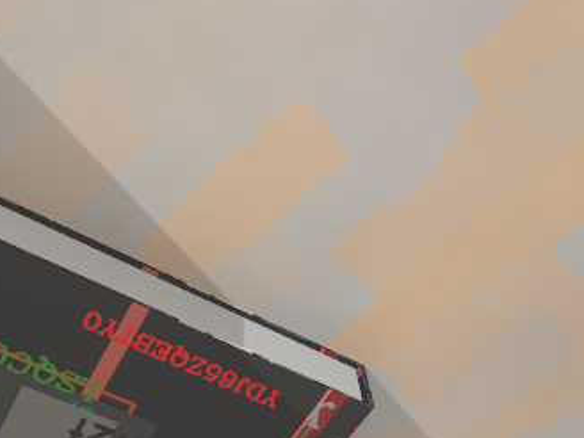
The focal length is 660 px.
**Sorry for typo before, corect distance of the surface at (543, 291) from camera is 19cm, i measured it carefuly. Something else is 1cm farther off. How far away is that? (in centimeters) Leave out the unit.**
20

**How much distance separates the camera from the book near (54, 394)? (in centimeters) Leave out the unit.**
17

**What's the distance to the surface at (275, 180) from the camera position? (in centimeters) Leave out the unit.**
17

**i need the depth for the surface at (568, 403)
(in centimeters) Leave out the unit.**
21

